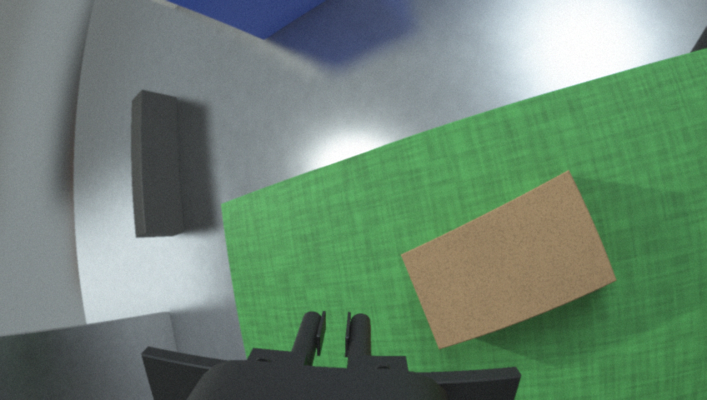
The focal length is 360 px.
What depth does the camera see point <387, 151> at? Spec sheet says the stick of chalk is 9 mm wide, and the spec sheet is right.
361 mm
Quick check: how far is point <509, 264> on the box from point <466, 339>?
69 mm
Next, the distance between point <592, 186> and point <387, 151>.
197 mm
